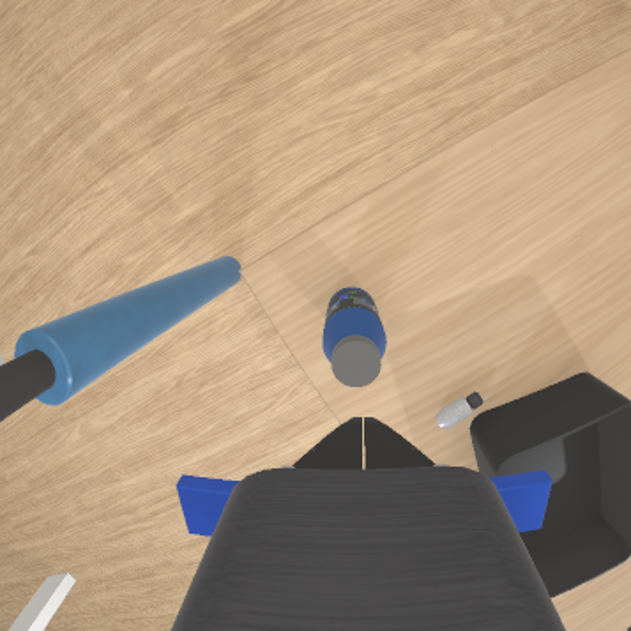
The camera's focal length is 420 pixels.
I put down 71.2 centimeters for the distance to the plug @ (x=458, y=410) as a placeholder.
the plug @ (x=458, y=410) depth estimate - 39 centimeters
